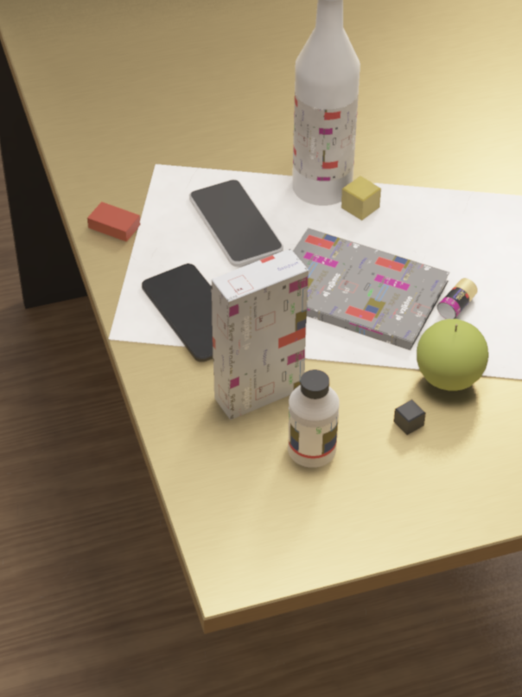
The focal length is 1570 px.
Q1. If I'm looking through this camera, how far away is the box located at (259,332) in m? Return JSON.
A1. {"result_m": 1.65}

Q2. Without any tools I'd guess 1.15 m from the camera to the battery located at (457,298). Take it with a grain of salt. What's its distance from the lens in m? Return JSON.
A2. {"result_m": 1.82}

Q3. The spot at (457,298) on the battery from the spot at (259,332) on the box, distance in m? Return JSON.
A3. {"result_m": 0.29}

